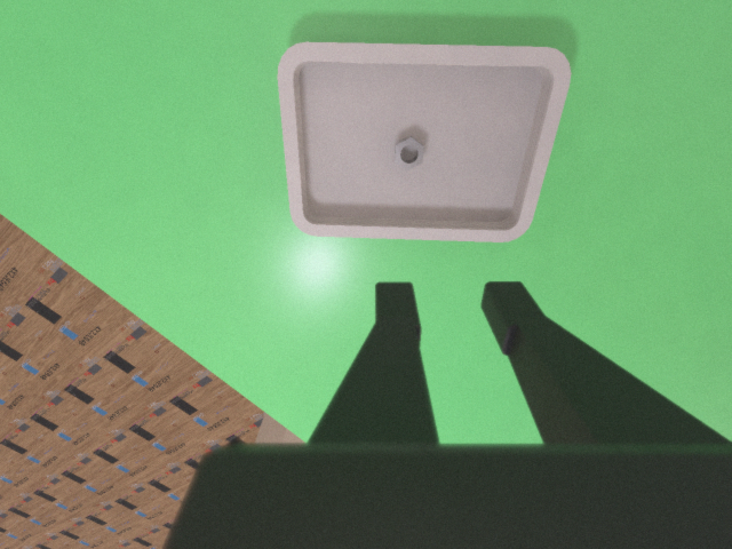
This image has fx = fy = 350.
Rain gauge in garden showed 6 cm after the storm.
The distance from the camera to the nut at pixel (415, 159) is 20 cm.
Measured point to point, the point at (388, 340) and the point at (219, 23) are 20 cm apart.
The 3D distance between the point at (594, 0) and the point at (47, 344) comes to 210 cm.
